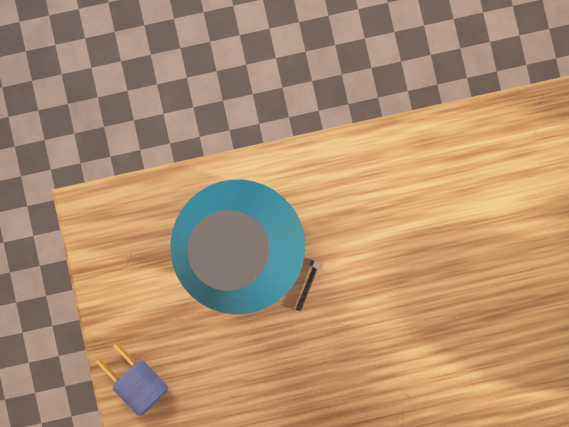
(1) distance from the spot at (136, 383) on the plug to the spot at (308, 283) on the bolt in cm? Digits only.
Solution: 10.7
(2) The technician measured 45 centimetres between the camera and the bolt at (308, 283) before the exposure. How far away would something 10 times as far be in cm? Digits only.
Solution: 450
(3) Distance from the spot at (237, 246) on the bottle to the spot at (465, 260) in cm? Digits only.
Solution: 18.9
